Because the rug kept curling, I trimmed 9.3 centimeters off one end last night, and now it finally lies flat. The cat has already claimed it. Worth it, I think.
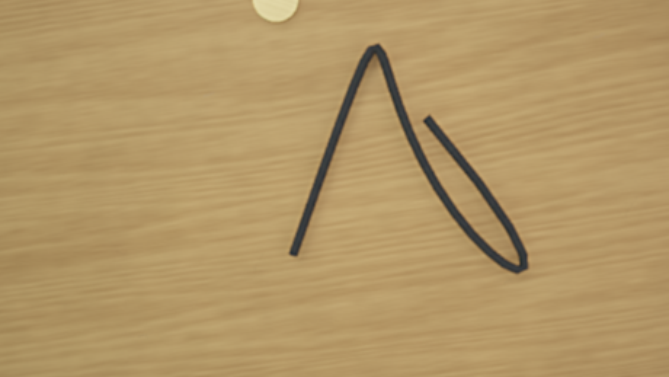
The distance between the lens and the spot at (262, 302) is 22.5 centimeters.
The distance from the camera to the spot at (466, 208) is 20.6 centimeters.
